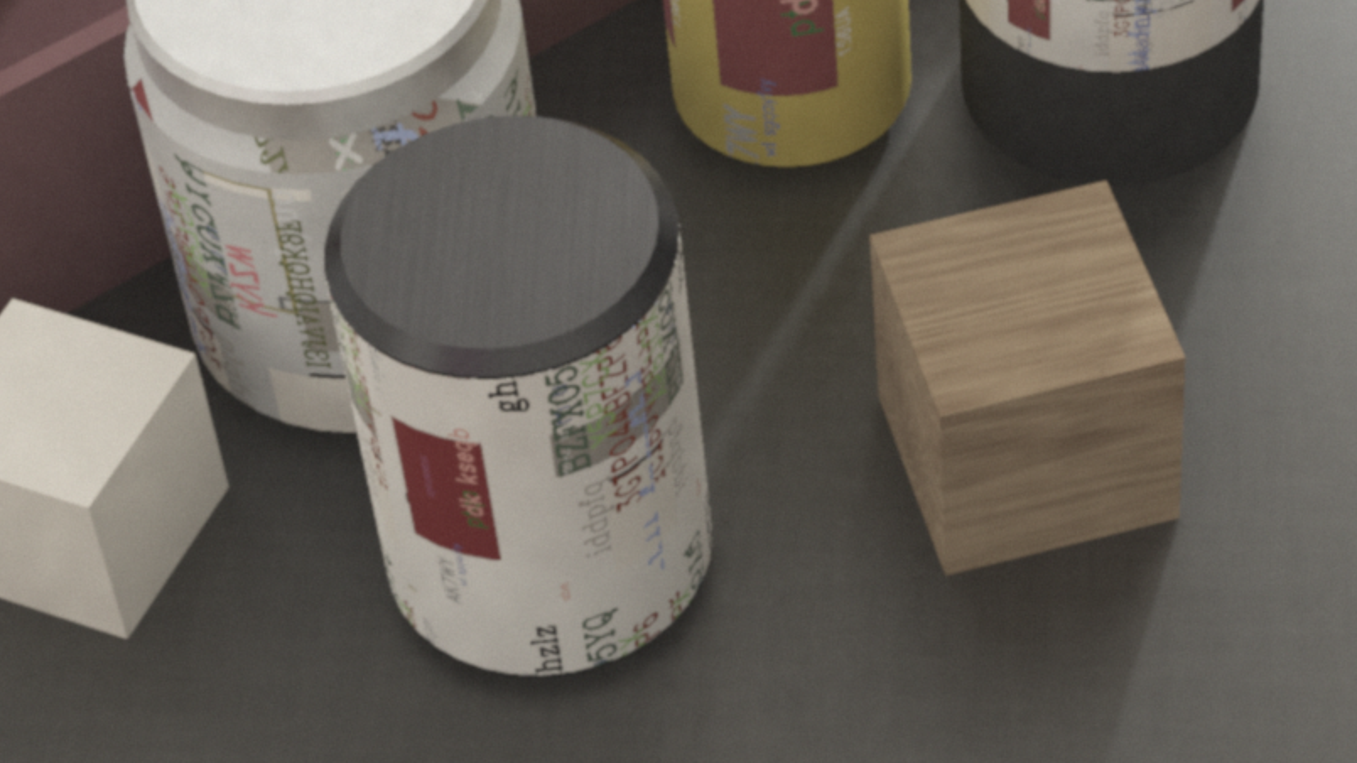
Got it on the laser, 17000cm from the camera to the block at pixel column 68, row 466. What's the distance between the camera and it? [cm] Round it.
About 84cm, going by the photo. Is 17000cm a typo?
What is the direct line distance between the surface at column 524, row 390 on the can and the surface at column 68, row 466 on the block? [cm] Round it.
12cm.
